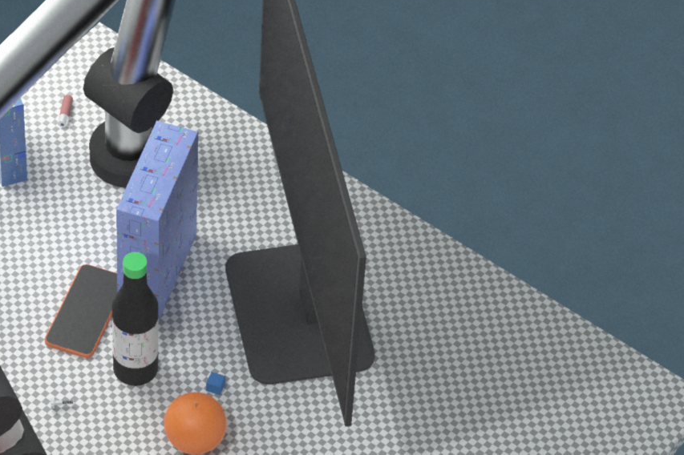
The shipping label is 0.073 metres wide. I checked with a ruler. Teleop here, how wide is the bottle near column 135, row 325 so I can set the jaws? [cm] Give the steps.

Distance ≈ 390.4 cm
Endpoints: (112, 319), (158, 319)
Size in the image = 158 - 112 = 46 px
Focal length ≈ 3030 px
Actual size = distance × size in the image / focal length = 390.4 × 46 / 3030 = 5.9 cm
